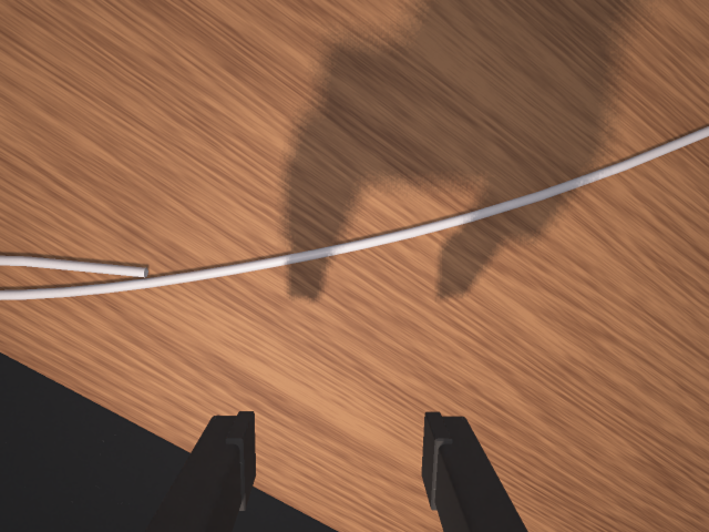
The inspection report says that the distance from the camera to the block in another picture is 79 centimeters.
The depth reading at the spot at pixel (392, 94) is 20 centimeters.
